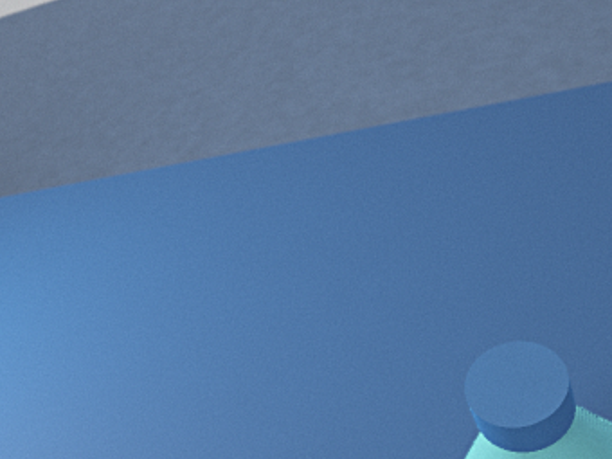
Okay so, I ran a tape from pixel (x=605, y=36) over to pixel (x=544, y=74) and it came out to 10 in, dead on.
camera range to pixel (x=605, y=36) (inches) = 93
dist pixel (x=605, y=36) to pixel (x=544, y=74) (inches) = 10
